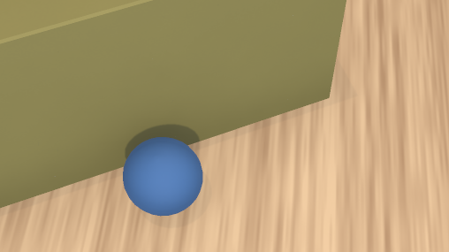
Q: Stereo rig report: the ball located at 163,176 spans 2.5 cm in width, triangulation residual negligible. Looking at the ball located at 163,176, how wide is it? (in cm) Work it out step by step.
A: Actual span = 2.5 cm (from the question)
So the width is 2.5 cm.
